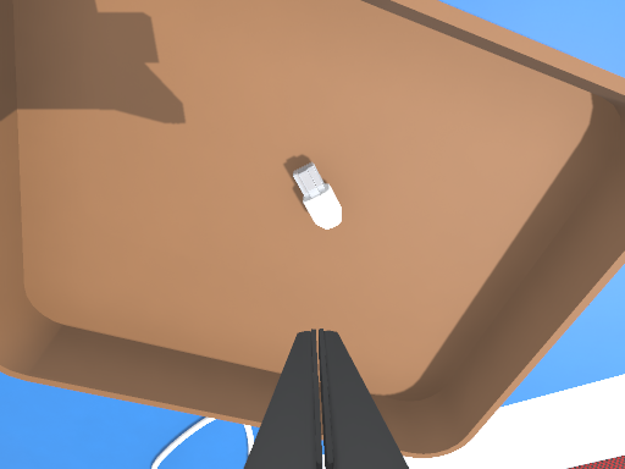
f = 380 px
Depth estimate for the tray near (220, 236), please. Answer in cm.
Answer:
approximately 22.5 cm
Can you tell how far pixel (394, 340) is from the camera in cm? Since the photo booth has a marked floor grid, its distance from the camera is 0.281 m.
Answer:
28.1 cm
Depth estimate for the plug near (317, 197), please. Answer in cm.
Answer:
approximately 20.9 cm
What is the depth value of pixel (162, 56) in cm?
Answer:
approximately 18.8 cm
